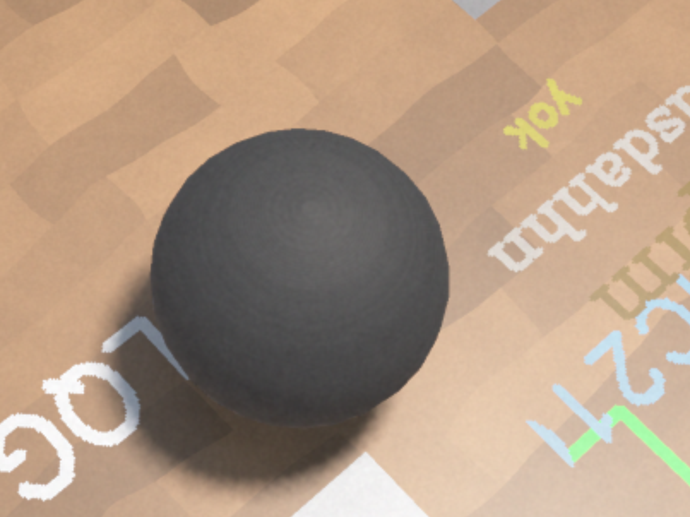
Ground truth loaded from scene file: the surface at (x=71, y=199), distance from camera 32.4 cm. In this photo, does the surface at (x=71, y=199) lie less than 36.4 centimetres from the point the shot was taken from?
yep
